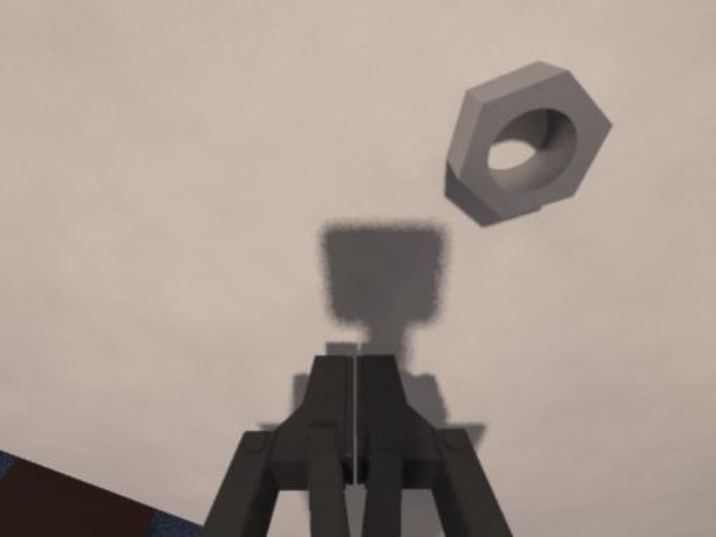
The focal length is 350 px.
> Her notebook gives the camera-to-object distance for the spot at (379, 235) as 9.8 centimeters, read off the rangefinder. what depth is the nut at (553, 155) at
That's 7.7 centimeters.
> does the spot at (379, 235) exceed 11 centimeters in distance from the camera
no
